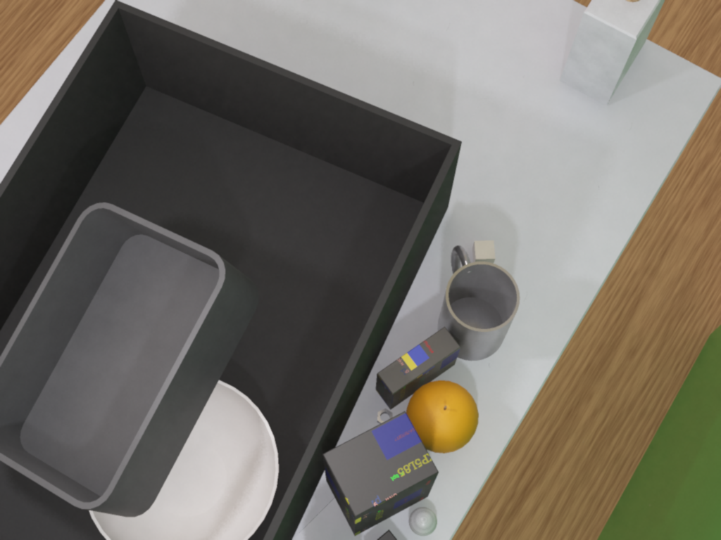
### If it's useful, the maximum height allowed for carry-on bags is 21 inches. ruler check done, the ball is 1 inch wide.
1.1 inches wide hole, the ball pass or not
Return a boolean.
true

